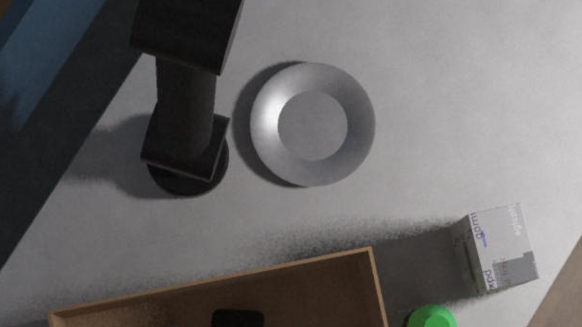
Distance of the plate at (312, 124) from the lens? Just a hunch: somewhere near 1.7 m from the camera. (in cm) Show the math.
True size ≈ 15.5 cm
Edge pixels: (268, 80), (356, 168)
Size in pixels = √((356 − 268)² + (168 − 80)²) = 124 px
Focal length ≈ 1800 px
Depth = focal length × true size / size in pixels = 1800 × 15.5 / 124 = 225.0 cm
